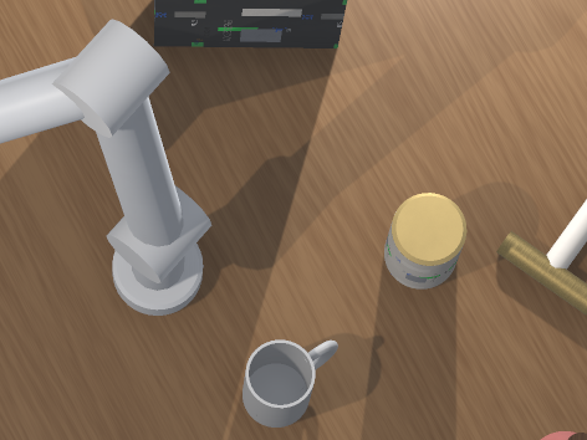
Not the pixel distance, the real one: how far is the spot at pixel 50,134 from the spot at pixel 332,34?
0.3 m
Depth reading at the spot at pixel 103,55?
2.91 m
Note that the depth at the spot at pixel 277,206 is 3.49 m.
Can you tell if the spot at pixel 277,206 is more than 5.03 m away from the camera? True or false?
false
